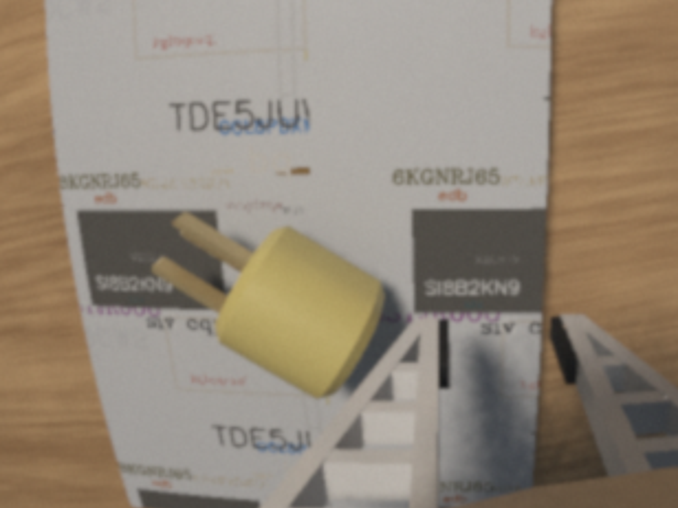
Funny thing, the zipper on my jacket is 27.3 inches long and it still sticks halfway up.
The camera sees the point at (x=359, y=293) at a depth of 5.8 inches.
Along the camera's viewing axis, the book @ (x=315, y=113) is 6.3 inches out.
